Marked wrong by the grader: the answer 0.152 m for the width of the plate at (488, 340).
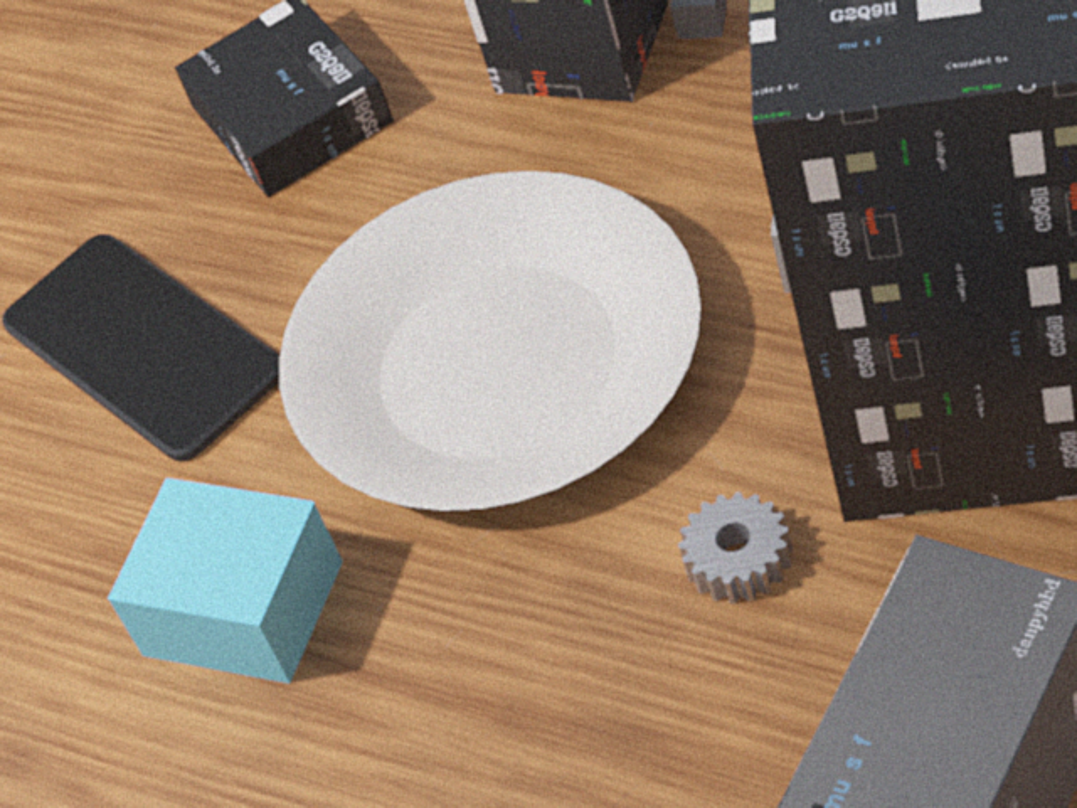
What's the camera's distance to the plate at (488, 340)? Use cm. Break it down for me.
Actual span: about 18.8 cm
Edge pixels: (299, 435), (681, 244)
Span in the image = sqrt((681 - 299)^2 + (435 - 244)^2) = 427 px
Focal length: about 2800 px
Distance = focal length * actual span / span in the image = 2800 * 18.8 / 427 = 123.3 cm
